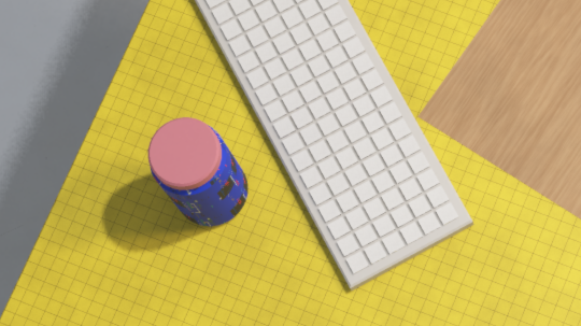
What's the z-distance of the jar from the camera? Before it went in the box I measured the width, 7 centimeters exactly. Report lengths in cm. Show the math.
Real size ≈ 7.0 cm (as stated)
Endpoints: (168, 195), (227, 147)
Size in the image = √((227 - 168)² + (195 - 147)²) = 76 px
Focal length ≈ 2120 px
Depth = focal length × real size / size in the image = 2120 × 7.0 / 76 = 195.3 cm
